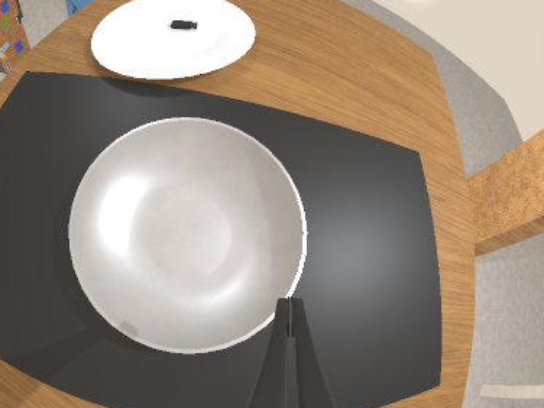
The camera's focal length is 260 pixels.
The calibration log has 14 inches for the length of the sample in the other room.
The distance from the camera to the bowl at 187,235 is 8.4 inches.
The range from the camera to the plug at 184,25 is 11.7 inches.
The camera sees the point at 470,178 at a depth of 46.3 inches.
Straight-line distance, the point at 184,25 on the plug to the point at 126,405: 17.9 inches.
